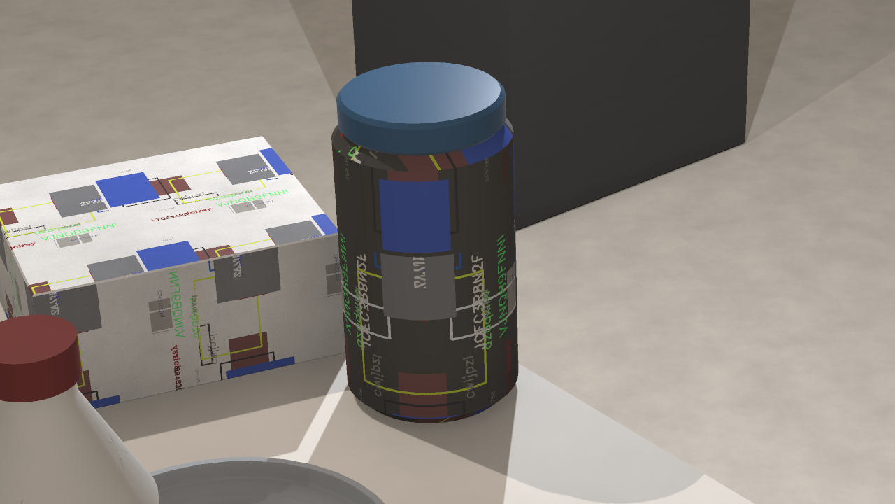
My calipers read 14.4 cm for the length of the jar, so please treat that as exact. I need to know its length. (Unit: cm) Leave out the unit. 14.4
